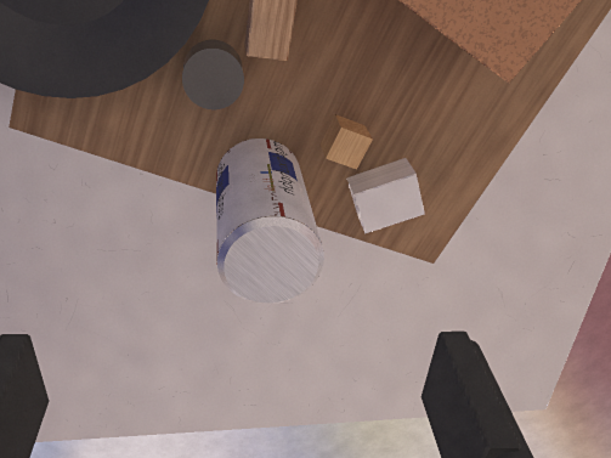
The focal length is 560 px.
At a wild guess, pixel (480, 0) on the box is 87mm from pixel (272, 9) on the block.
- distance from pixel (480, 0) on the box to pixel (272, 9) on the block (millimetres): 121
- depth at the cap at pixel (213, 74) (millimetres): 374
